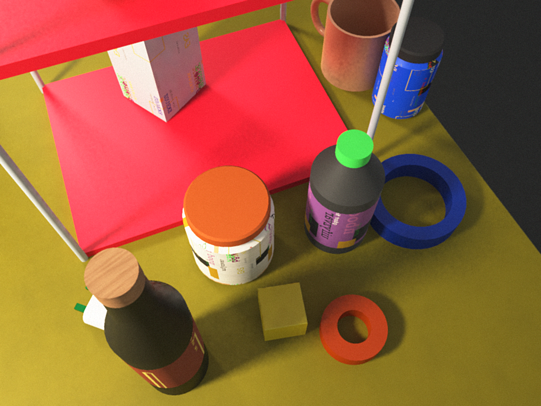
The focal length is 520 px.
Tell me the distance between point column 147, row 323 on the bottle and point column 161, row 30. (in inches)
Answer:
7.4 in
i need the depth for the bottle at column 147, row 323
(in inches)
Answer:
13 in
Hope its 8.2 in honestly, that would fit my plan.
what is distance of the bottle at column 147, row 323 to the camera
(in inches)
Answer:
13 in
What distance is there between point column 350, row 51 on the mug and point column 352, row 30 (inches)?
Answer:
3.5 in
